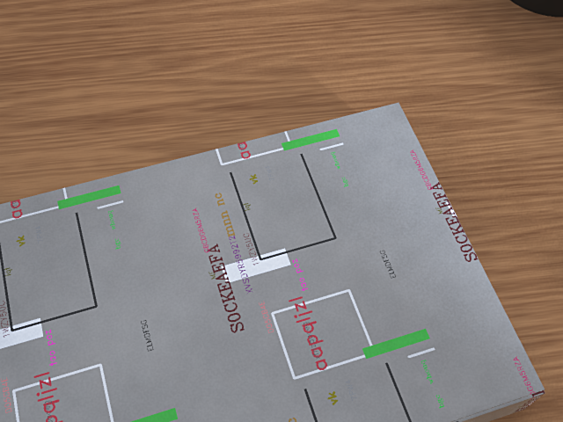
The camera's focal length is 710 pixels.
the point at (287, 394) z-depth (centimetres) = 24.2
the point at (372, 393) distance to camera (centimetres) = 24.3
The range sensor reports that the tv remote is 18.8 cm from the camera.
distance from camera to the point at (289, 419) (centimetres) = 23.8
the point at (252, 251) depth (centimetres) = 26.9
